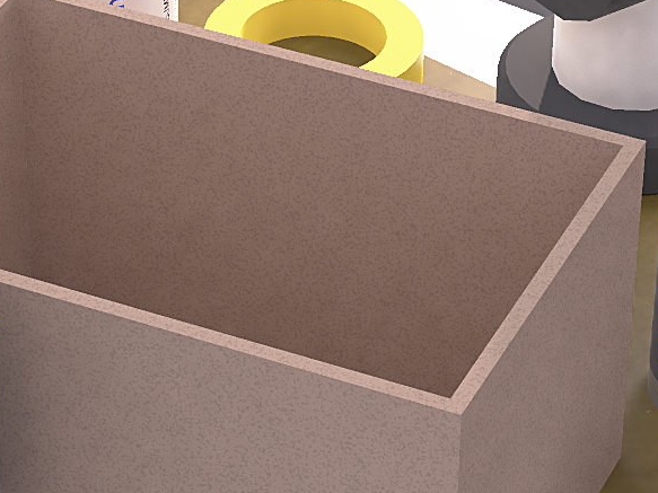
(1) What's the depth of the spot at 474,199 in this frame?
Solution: 1.41 metres
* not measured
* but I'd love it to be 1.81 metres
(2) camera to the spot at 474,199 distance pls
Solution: 1.41 metres
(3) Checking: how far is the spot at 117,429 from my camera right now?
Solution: 1.29 metres
